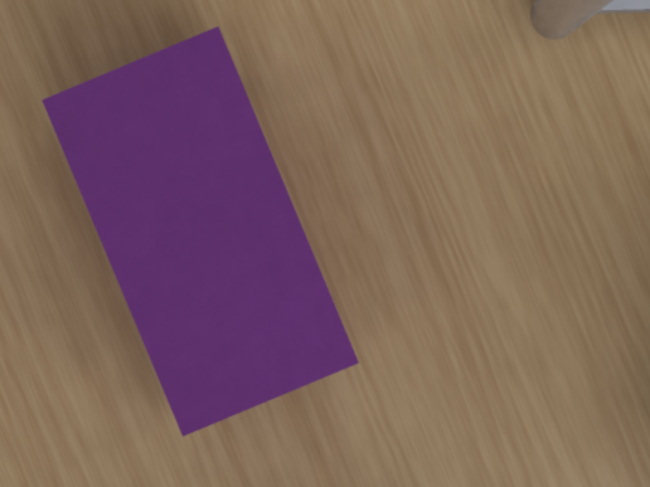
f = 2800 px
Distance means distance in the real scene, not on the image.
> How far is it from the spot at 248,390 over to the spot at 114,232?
37 mm
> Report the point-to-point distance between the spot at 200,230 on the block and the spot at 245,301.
15 mm
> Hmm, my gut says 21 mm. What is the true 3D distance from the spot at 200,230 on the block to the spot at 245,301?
15 mm
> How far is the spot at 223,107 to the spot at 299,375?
50 mm
